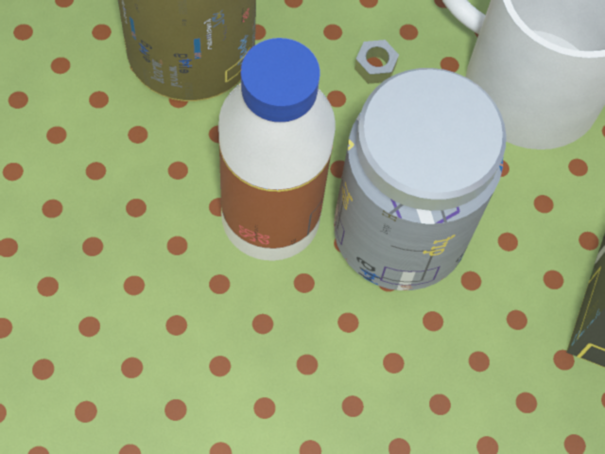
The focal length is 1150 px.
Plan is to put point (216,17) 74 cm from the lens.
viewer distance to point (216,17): 51.5 cm
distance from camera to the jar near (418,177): 45.5 cm
